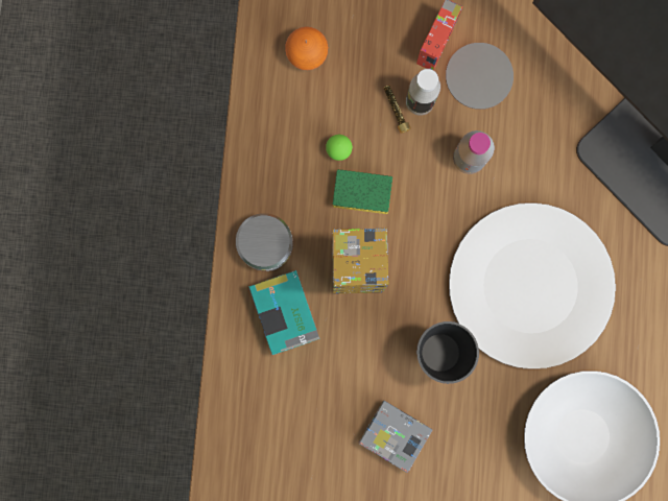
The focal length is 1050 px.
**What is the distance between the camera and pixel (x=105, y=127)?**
8.5 ft.

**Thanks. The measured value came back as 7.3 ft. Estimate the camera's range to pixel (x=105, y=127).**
7.3 ft.

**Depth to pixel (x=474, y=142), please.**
4.2 ft.

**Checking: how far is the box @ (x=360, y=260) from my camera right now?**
4 ft.

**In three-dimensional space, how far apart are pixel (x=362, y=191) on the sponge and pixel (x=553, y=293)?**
0.9 ft.

